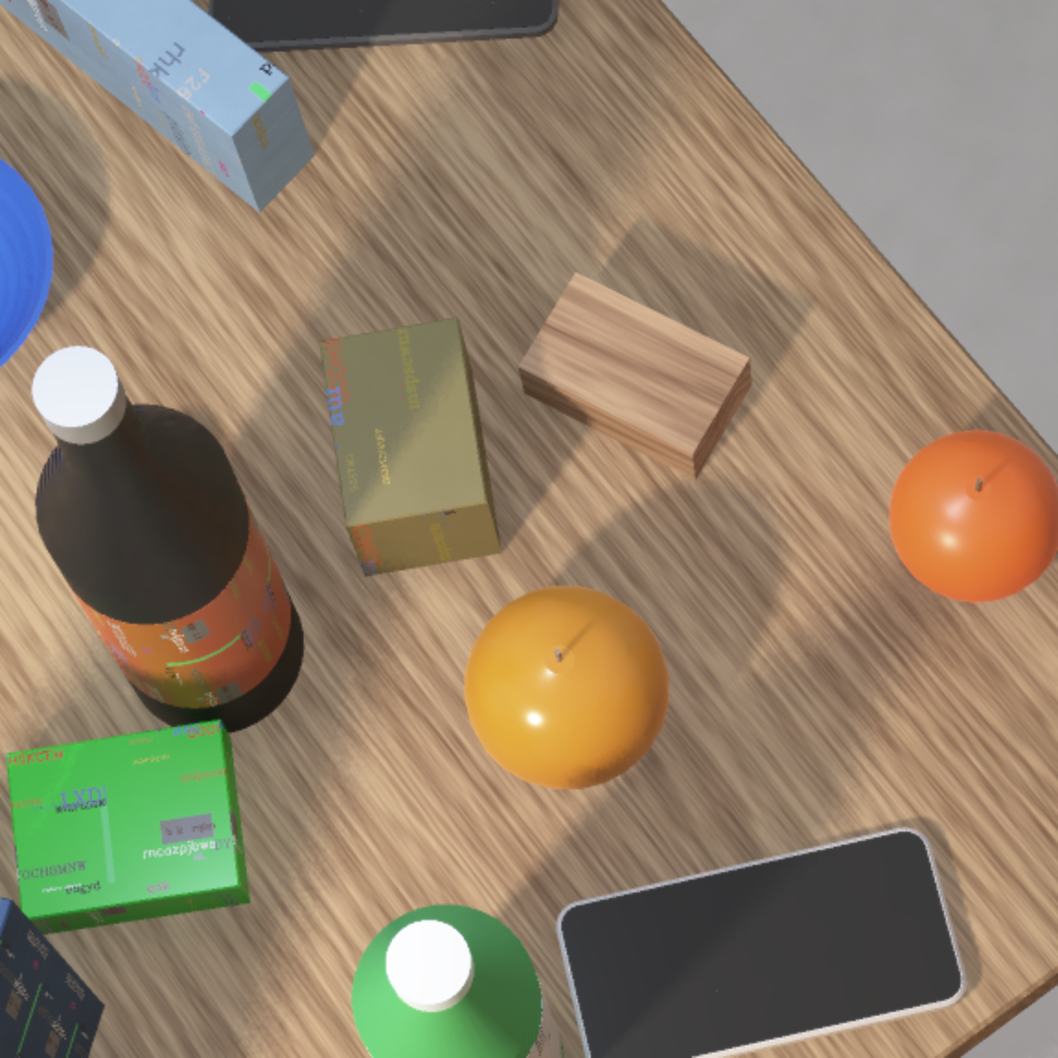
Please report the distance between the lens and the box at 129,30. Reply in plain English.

The box at 129,30 sits 1.61 m from the camera.

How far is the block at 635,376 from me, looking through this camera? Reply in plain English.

The block at 635,376 has a depth from the camera of 1.57 m.

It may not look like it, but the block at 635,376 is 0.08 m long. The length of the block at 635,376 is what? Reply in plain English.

Along its longest axis, the block at 635,376 measures 0.08 m.

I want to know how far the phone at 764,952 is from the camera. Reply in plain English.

The phone at 764,952 sits 1.37 m from the camera.

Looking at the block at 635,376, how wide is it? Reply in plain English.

The physical width of the block at 635,376 comes out to 0.05 m.

